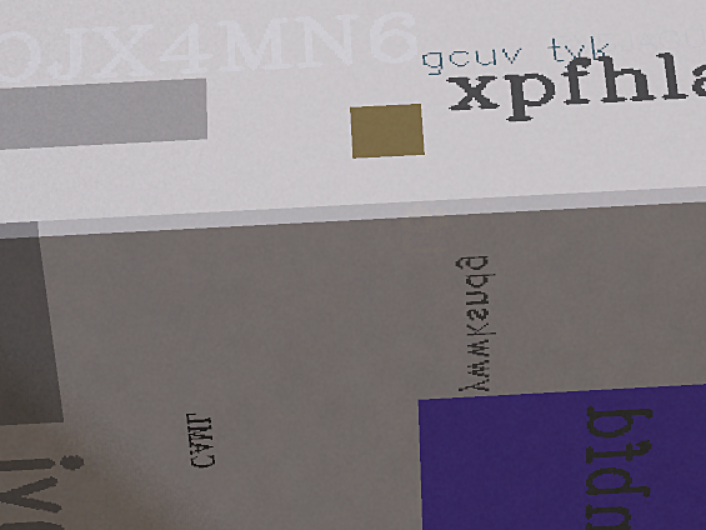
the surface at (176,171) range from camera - 11.5 inches
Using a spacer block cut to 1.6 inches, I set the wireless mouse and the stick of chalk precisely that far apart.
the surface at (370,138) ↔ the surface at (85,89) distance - 0.9 inches
